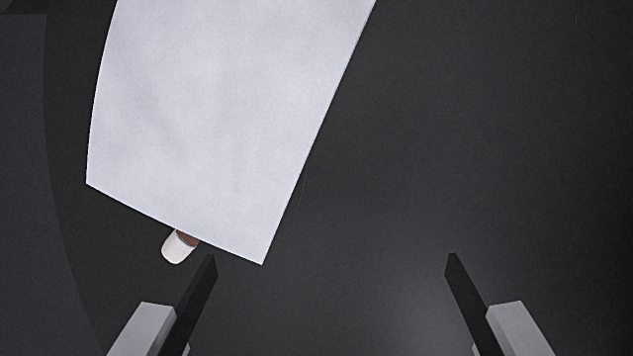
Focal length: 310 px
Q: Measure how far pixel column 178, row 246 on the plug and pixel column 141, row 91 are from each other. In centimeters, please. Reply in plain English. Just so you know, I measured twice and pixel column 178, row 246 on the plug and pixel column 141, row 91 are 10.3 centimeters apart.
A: Based on your figure, 10.3 centimeters.
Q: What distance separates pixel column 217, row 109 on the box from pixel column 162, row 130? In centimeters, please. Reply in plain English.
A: 3.3 centimeters
